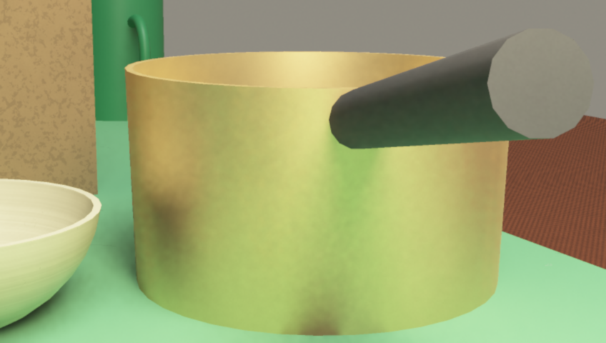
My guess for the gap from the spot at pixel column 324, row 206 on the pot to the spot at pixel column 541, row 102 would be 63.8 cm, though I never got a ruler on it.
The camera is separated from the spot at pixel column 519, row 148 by 505.9 cm.
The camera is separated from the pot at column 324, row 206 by 36.6 cm.
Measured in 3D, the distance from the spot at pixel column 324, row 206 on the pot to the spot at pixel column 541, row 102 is 17.9 cm.
